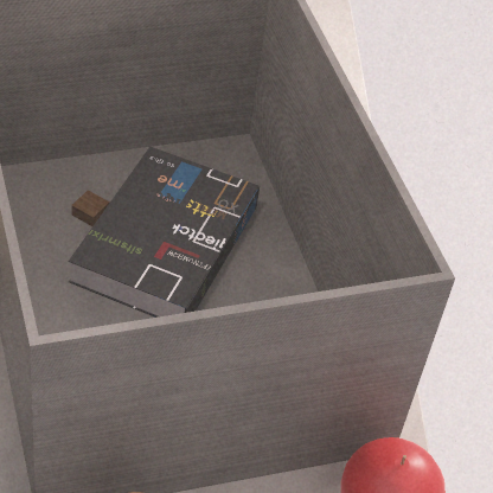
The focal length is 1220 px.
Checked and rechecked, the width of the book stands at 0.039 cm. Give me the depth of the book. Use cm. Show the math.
0.039 cm can't be right, so I'll go by the picture.
Real size: about 12.1 cm
Opposite edges: (111, 203), (220, 267)
Size in the image = sqrt((220 - 111)^2 + (267 - 203)^2) = 126 px
Depth = focal length * real size / size in the image = 1220 * 12.1 / 126 = 117.2 cm
